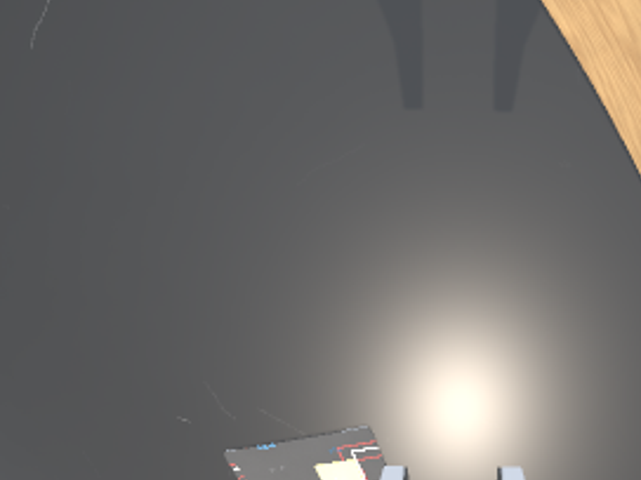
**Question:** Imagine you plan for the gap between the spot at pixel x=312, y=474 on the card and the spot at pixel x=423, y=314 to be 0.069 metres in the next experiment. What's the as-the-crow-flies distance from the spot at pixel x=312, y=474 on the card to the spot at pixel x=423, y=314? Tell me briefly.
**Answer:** I'd say 0.11 metres.

